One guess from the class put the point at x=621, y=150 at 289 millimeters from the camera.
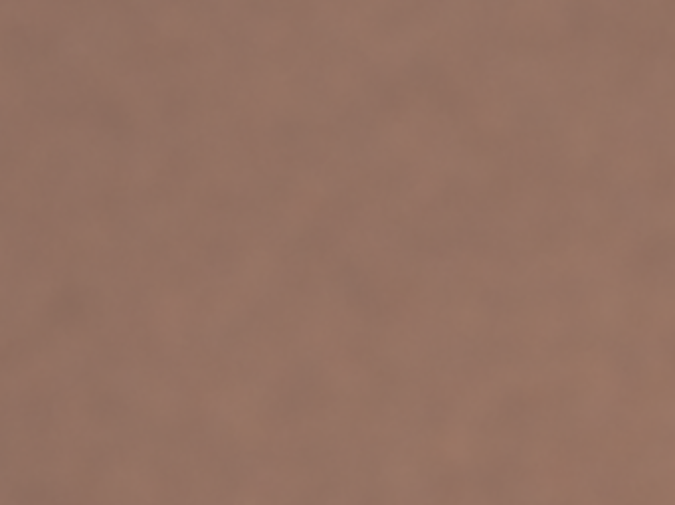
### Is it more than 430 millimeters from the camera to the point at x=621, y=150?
yes

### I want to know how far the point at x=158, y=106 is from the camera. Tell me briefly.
The camera is separated from the point at x=158, y=106 by 545 millimeters.

